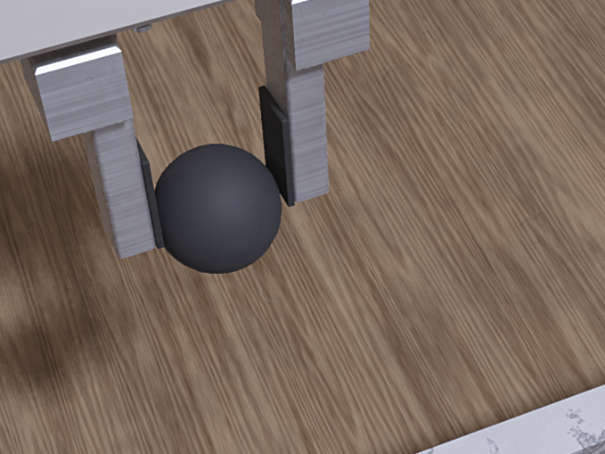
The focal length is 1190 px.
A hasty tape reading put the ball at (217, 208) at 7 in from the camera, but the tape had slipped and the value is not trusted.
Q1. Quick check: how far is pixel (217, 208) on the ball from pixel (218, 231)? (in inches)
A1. Estimated: 0.3 in.

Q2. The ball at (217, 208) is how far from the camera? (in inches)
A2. It's roughly 13.6 in from the lens.

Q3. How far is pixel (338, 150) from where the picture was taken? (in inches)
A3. I'd say 29.2 in.

